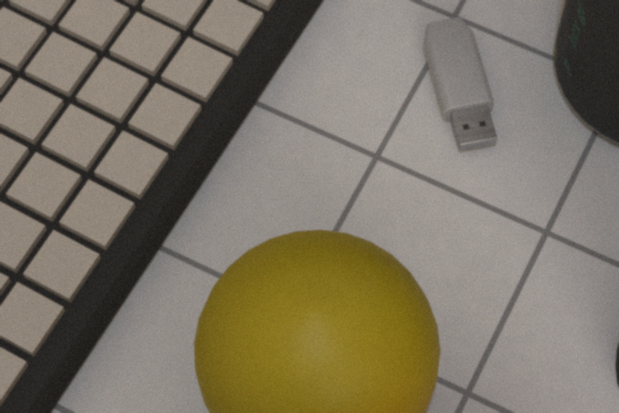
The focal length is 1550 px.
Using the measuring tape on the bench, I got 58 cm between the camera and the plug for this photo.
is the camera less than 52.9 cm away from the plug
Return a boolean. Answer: False
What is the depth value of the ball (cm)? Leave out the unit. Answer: 46.5
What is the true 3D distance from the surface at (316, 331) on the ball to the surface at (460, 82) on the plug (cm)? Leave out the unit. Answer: 15.3
